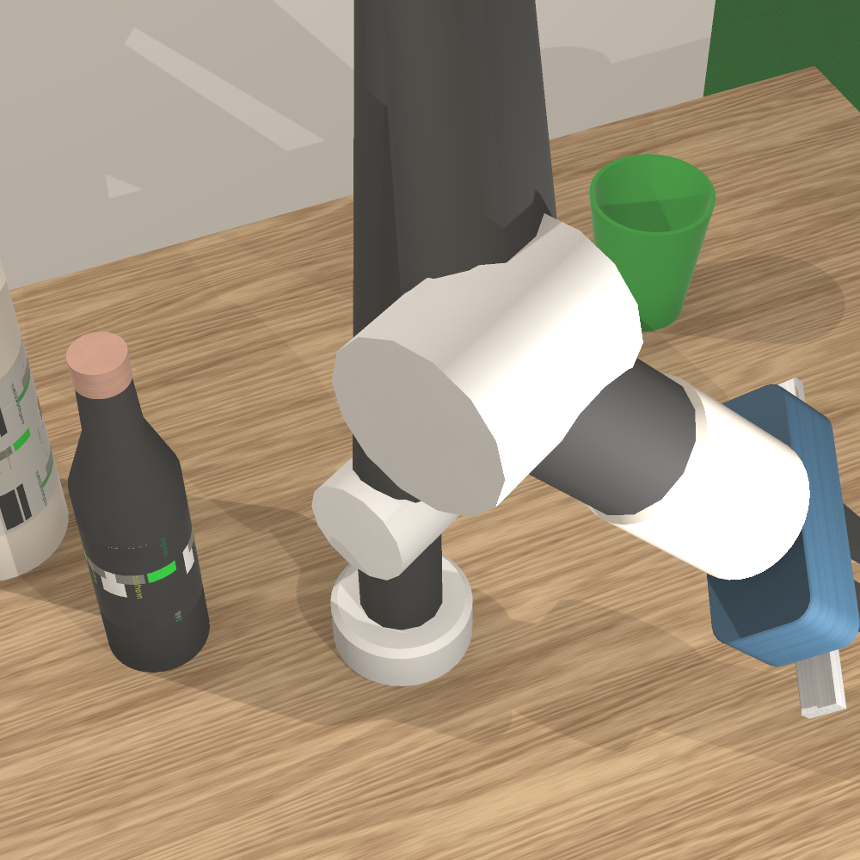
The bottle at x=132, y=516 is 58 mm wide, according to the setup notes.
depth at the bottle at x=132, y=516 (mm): 874
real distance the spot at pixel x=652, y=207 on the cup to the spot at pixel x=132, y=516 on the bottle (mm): 459
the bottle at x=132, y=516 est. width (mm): 58
